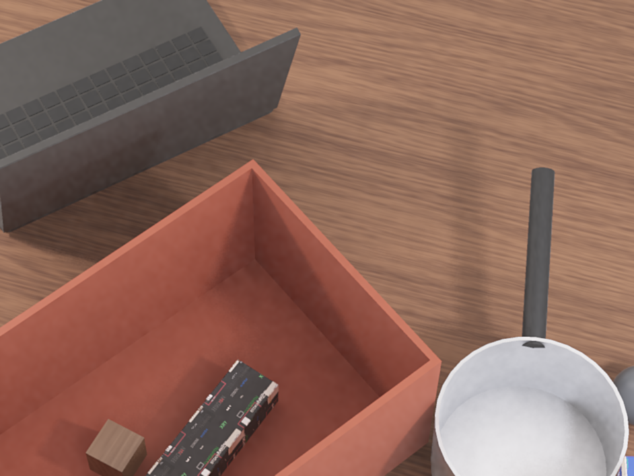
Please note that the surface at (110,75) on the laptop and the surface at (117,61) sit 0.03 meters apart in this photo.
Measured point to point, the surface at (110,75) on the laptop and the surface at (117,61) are 0.03 meters apart.
